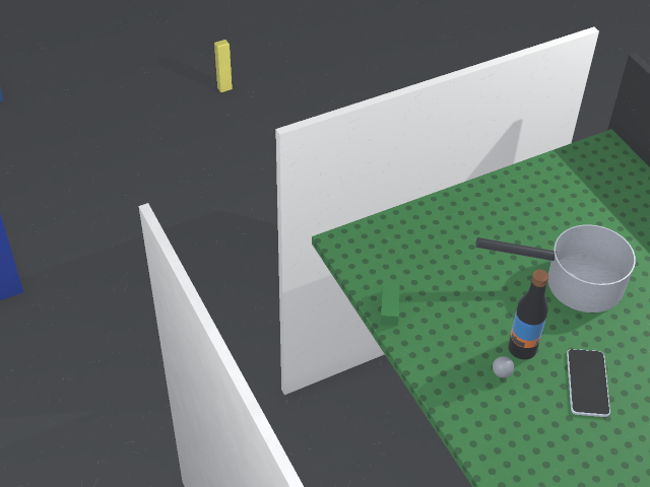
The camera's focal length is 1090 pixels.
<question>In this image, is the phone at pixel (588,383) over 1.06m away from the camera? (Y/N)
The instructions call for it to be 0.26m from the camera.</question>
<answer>Y</answer>
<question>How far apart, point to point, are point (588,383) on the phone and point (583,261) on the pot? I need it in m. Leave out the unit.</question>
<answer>0.33</answer>
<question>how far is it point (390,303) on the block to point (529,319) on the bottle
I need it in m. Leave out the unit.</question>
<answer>0.3</answer>
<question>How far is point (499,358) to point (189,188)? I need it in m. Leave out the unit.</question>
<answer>1.76</answer>
